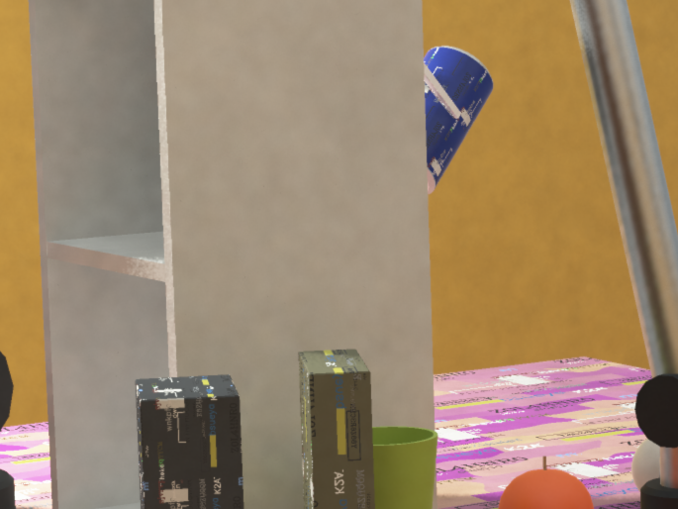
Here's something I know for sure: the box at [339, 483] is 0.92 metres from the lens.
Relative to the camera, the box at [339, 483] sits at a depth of 0.92 metres.
